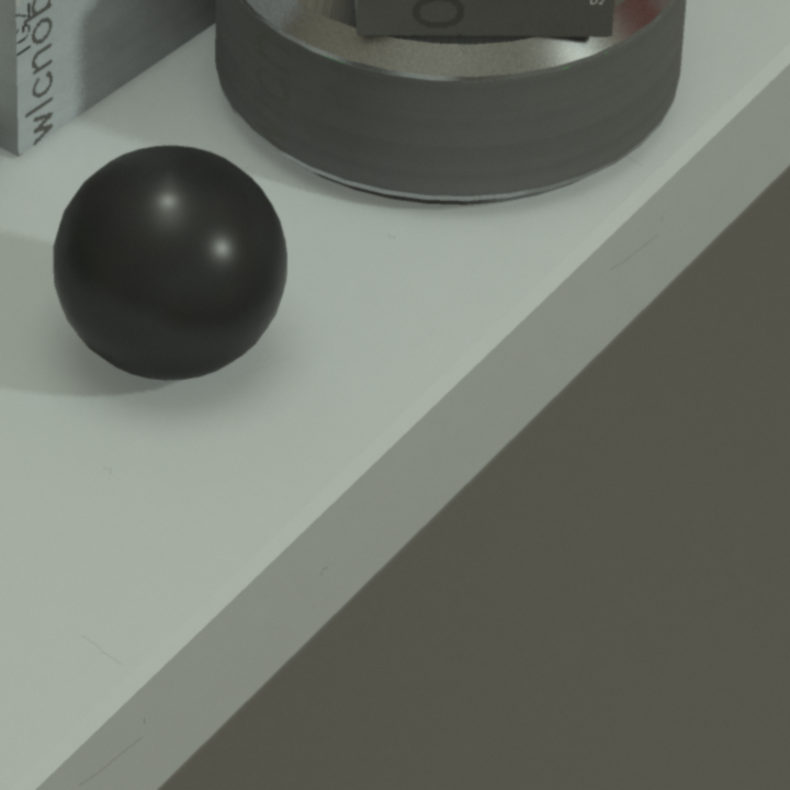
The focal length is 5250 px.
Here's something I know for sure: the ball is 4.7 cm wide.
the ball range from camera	104.1 cm
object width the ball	4.7 cm
